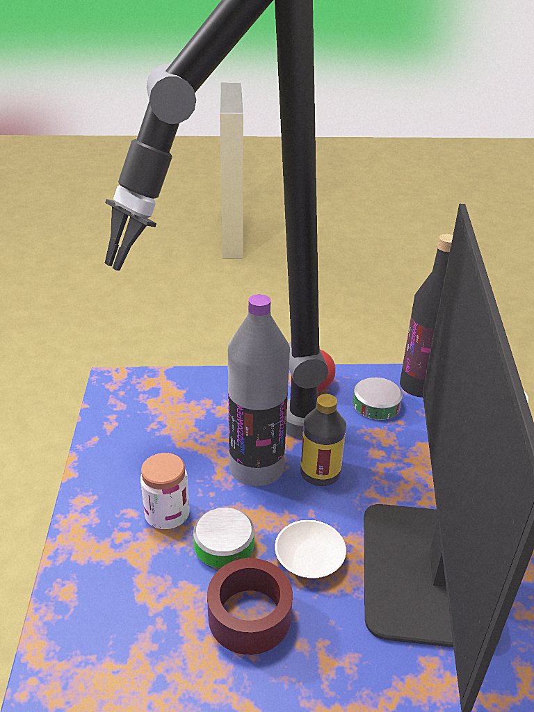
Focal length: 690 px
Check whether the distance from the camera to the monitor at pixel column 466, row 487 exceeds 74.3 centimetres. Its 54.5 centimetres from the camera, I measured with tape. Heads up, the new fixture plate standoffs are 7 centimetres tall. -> No.
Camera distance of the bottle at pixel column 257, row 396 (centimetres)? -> The bottle at pixel column 257, row 396 sits 72.5 centimetres from the camera.
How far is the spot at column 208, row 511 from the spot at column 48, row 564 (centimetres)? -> A straight line from the spot at column 208, row 511 to the spot at column 48, row 564 would be 17.3 centimetres long.
